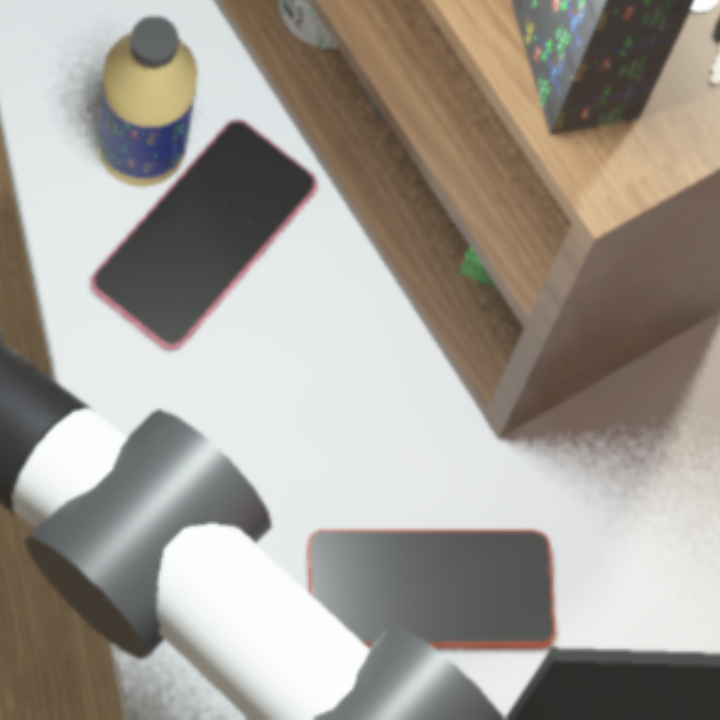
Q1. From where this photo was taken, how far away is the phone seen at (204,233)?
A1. 2.18 meters

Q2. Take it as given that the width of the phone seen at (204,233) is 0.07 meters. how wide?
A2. 0.07 meters

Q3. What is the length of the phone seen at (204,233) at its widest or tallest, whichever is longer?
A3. 0.15 meters

